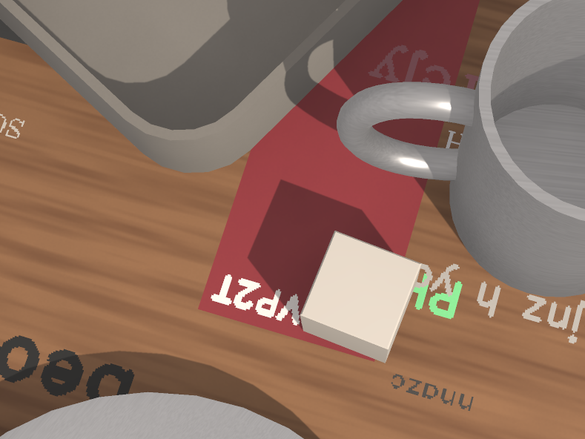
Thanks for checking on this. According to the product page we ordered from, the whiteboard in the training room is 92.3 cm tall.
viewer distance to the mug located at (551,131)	37.4 cm
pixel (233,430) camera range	34.1 cm
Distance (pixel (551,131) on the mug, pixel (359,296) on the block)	9 cm
